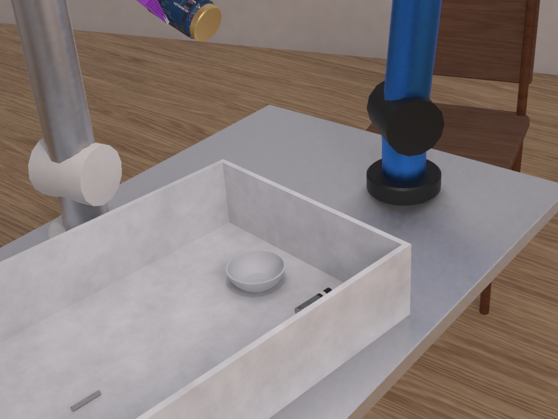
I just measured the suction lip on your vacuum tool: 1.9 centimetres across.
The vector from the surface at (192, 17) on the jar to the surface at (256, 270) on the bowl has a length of 48.9 centimetres.
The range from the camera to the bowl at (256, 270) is 125.8 centimetres.
